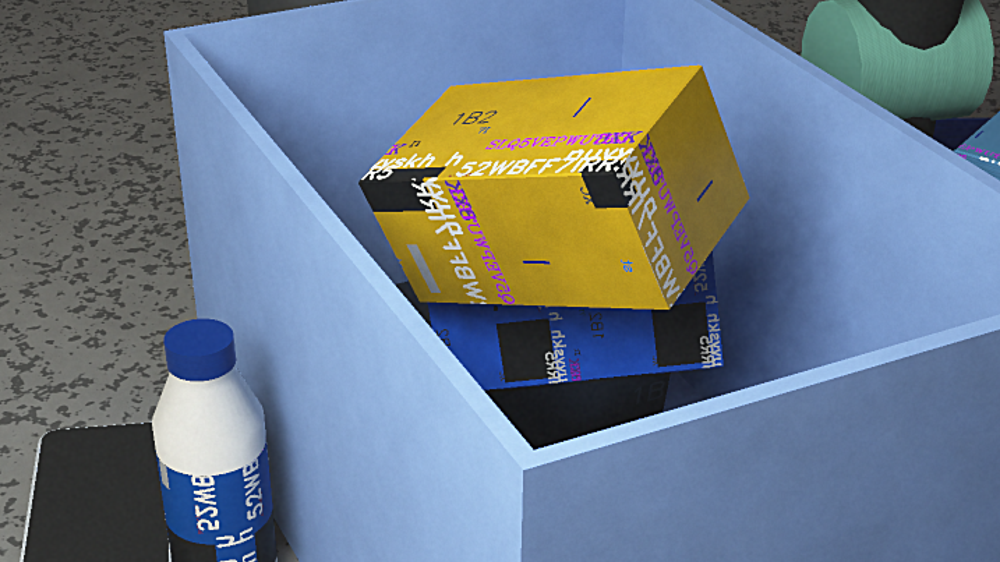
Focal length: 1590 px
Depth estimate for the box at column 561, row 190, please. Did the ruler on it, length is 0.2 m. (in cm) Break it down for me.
Real span = 20.0 cm, as given
Edge pixels: (374, 212), (743, 182)
Apparent span = sqrt((743 - 374)^2 + (212 - 182)^2) = 370 px
Distance = focal length * real span / apparent span = 1590 * 20.0 / 370 = 85.9 cm
